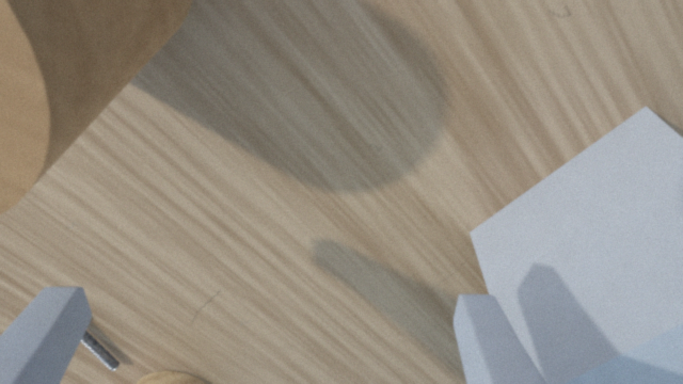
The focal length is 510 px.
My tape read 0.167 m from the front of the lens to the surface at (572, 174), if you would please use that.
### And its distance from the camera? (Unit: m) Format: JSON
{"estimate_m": 0.167}

